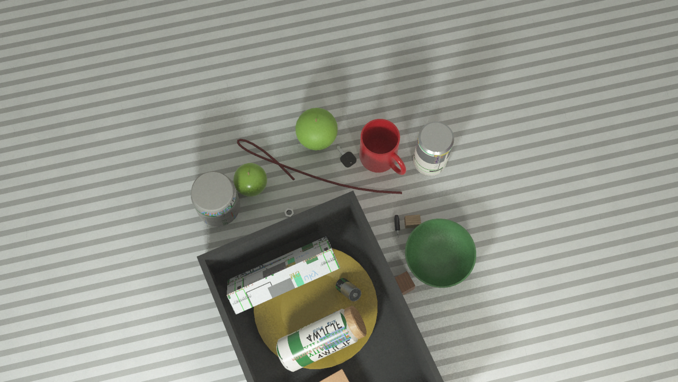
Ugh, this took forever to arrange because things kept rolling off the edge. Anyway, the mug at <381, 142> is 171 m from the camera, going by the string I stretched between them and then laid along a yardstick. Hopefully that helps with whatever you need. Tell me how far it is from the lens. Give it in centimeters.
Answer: Roughly 171 cm. The 171 m figure must have the wrong number or unit.
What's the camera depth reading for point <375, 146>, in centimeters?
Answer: 170 cm
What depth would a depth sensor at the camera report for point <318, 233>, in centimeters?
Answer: 165 cm
